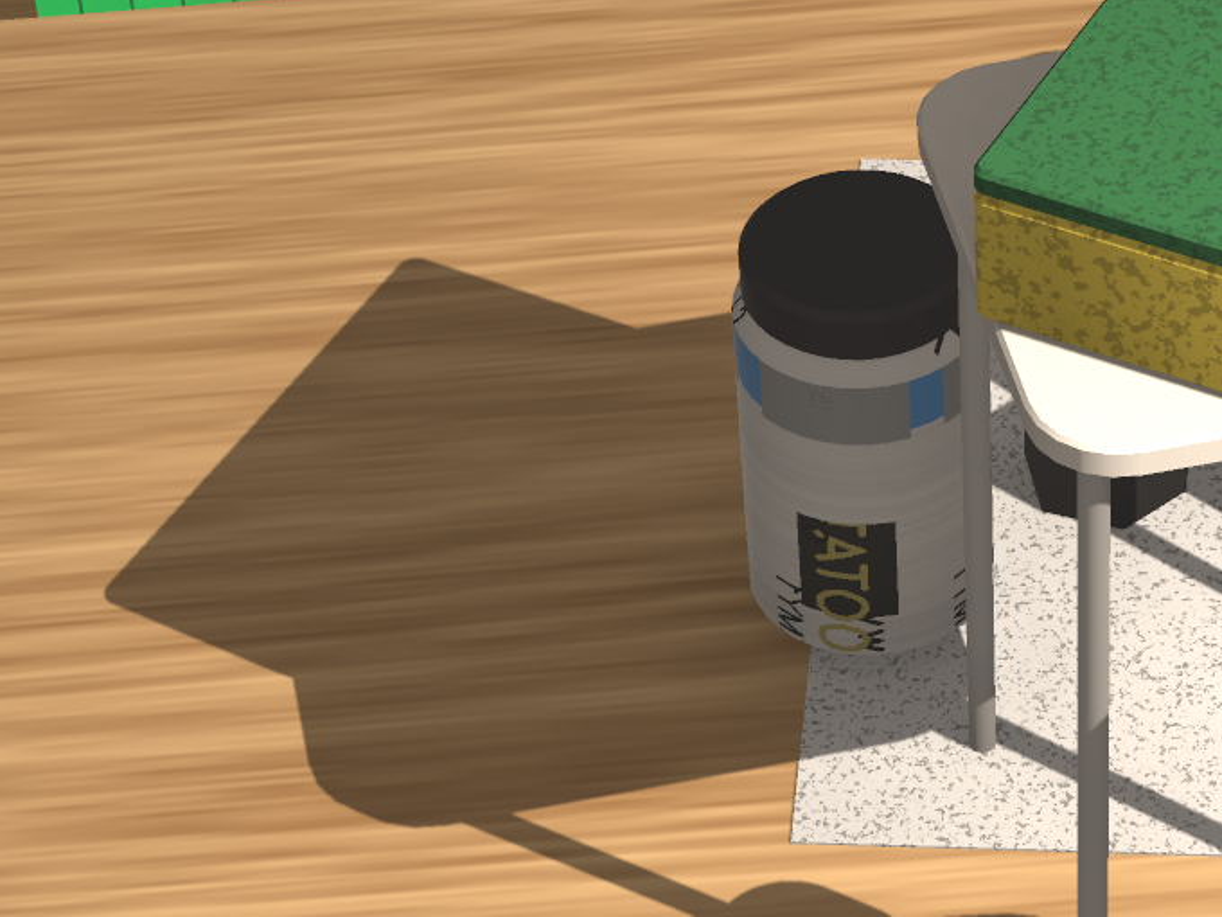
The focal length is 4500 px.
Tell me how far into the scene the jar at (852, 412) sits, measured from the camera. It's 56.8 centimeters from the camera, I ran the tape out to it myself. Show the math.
Distance = 56.8 cm (given)
There's nothing to calculate: the depth is 56.8 cm.
